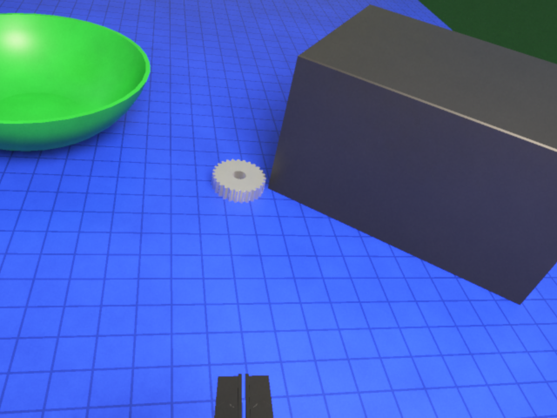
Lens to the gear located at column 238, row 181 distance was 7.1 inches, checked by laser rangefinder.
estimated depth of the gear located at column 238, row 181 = 7.1 inches
